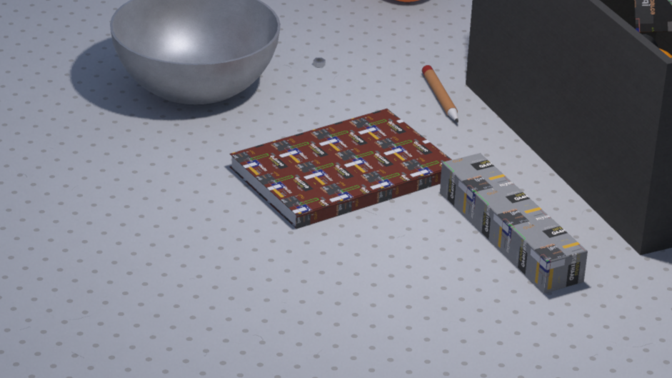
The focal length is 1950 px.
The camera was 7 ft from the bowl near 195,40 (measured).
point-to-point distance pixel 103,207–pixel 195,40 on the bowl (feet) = 1
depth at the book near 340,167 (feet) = 6
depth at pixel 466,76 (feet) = 7
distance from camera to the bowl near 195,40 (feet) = 7
